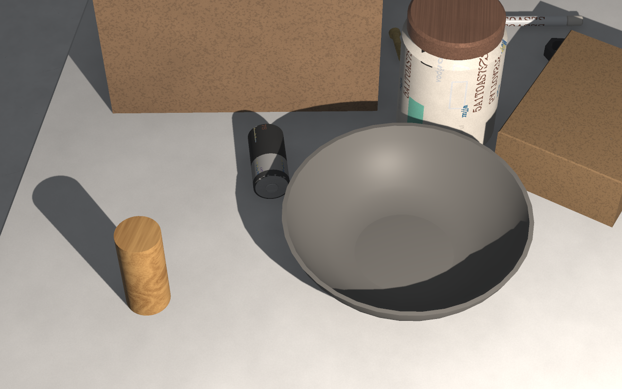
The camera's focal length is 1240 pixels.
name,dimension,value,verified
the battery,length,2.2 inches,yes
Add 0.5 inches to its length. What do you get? 2.7 inches
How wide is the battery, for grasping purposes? 1 inch
